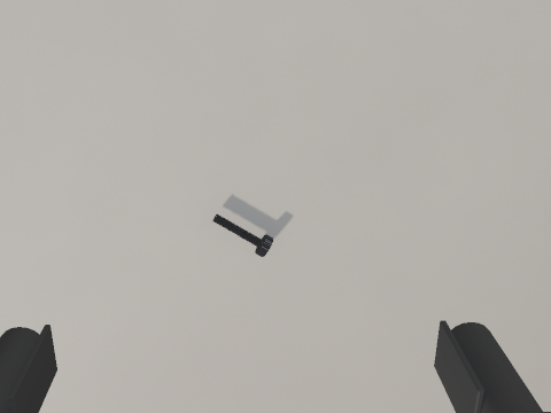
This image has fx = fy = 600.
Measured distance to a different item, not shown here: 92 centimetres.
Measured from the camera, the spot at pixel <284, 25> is 18 centimetres away.
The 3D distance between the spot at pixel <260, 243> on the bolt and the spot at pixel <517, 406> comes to 10 centimetres.
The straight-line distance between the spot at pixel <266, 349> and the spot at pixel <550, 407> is 11 centimetres.
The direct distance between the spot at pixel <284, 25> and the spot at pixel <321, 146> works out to 4 centimetres.
